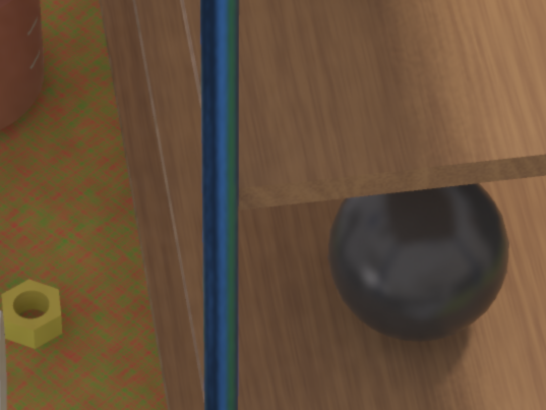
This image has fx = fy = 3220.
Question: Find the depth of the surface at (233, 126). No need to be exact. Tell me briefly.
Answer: Depth: 41 in.

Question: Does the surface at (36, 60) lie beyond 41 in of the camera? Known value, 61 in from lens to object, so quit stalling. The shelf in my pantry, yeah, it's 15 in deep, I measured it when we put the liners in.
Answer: yes

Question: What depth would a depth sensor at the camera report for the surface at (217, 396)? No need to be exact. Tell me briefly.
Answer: Depth: 46 in.

